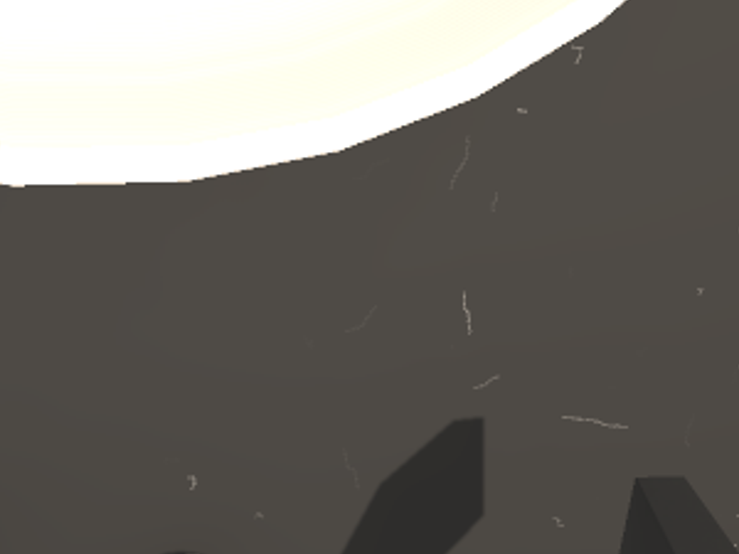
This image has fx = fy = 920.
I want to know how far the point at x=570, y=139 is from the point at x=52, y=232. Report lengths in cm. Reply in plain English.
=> Measured point to point, the point at x=570, y=139 and the point at x=52, y=232 are 6.9 cm apart.
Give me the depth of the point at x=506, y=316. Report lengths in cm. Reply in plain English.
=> The depth of the point at x=506, y=316 is 13.4 cm.
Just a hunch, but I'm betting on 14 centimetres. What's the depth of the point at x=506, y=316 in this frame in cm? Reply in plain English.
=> The z-distance from the camera to the point at x=506, y=316 is 13.4 cm.
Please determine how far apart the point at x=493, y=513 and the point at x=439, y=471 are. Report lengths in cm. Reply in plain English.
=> As the crow flies, the point at x=493, y=513 to the point at x=439, y=471 is 1.4 cm.
